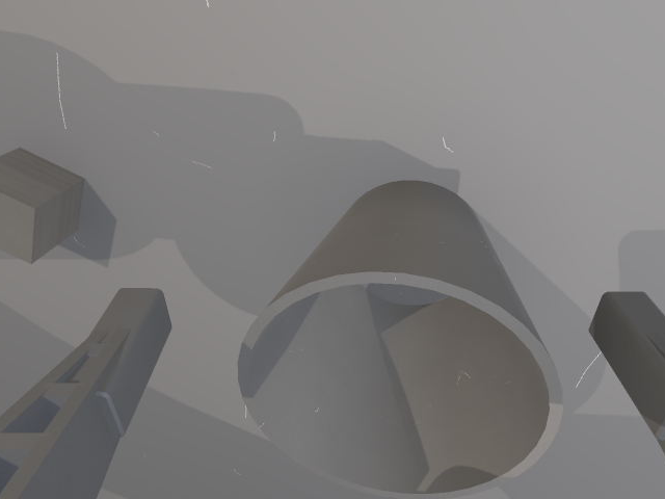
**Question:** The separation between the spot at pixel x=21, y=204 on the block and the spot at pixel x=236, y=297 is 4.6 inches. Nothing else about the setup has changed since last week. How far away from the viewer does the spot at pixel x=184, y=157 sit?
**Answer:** 9.4 inches

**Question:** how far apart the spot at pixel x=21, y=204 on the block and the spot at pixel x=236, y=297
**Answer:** 4.6 inches

